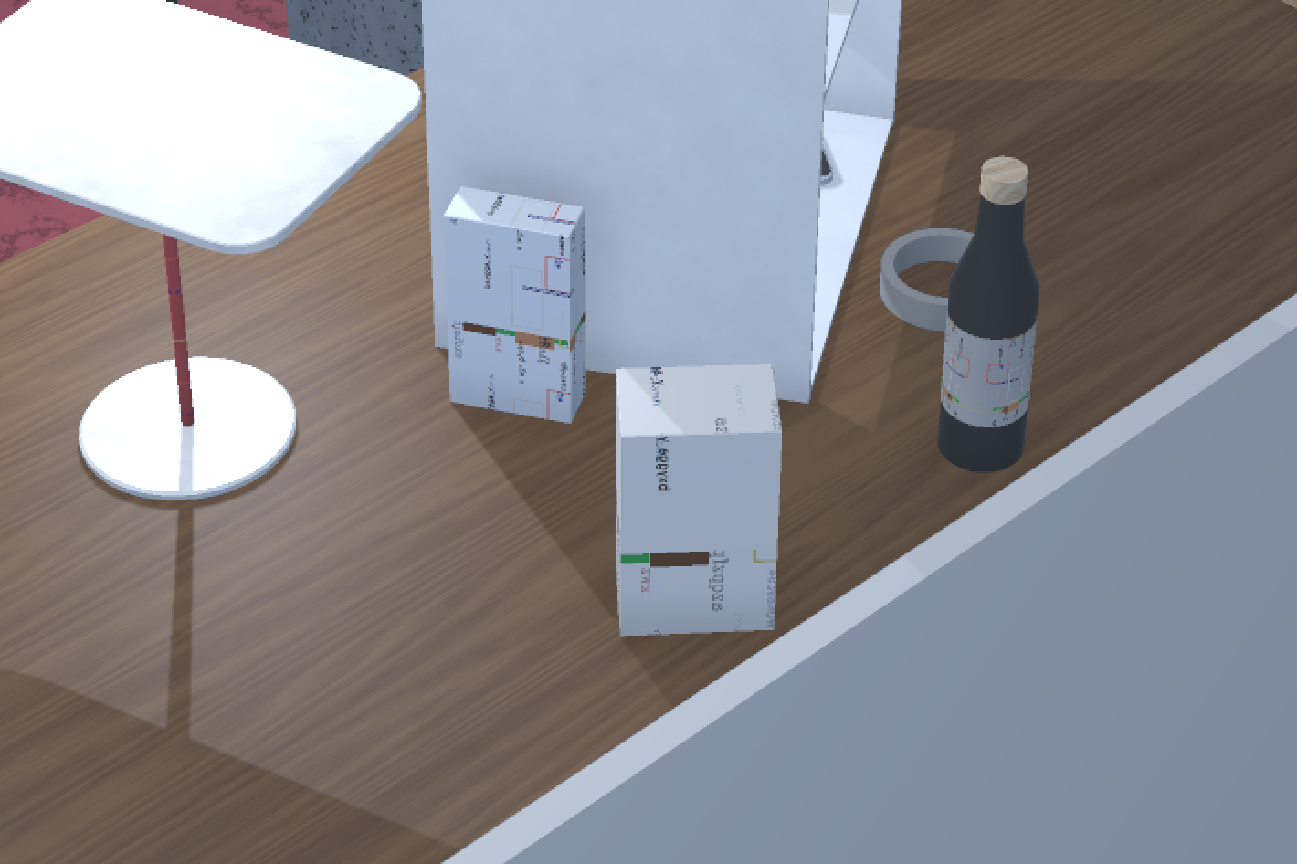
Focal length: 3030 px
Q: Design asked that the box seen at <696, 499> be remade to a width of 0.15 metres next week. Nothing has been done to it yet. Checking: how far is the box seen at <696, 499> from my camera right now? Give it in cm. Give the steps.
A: Actual size ≈ 10.0 cm
Opposite edges: (616, 499), (779, 499)
Apparent size = 779 - 616 = 163 px
Depth = focal length × actual size / apparent size = 3030 × 10.0 / 163 = 185.9 cm
